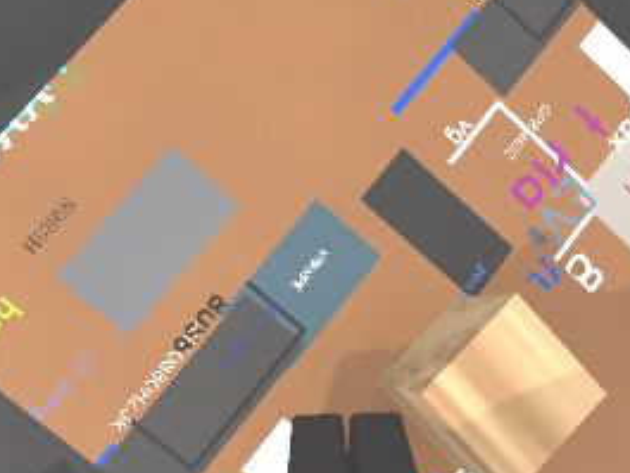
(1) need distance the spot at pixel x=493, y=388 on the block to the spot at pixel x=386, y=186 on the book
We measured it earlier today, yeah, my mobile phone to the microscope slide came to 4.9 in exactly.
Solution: Roughly 1.7 in
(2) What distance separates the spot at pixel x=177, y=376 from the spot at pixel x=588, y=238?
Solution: Roughly 3.4 in
